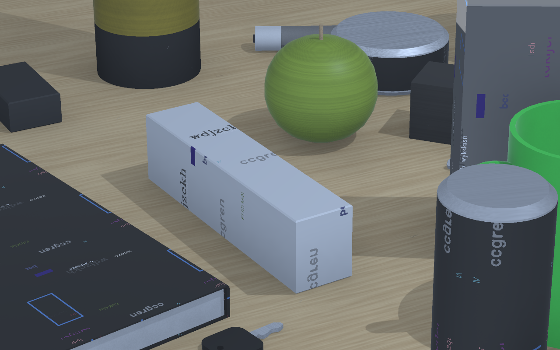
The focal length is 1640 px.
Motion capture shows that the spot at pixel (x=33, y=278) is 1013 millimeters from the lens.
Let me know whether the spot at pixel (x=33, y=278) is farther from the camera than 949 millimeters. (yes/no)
yes

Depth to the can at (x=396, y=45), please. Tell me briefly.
The depth is 1317 millimeters.

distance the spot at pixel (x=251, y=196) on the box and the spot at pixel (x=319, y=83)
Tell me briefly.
I get 168 millimeters.

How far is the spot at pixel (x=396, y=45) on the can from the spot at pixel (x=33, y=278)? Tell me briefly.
I get 426 millimeters.

